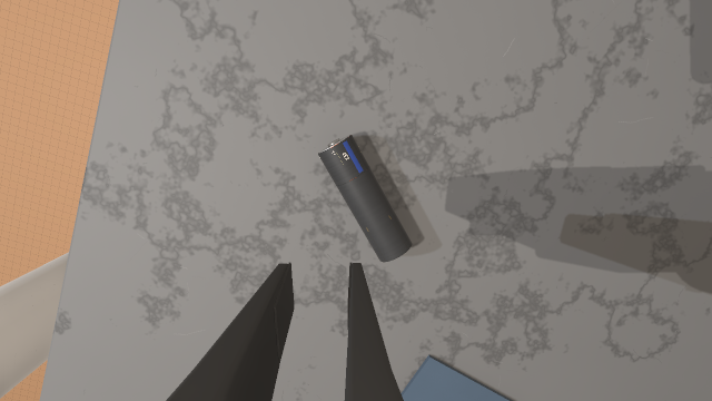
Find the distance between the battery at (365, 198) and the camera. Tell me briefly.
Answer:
The camera depth at the battery at (365, 198) is 0.211 m.
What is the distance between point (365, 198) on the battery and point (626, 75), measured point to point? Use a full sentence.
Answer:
The vector from point (365, 198) on the battery to point (626, 75) has a length of 0.159 m.
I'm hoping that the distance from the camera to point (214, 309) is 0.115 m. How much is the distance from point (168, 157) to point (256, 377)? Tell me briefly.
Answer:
Straight-line distance, point (168, 157) to point (256, 377): 0.177 m.
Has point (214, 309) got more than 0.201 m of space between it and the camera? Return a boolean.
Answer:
True
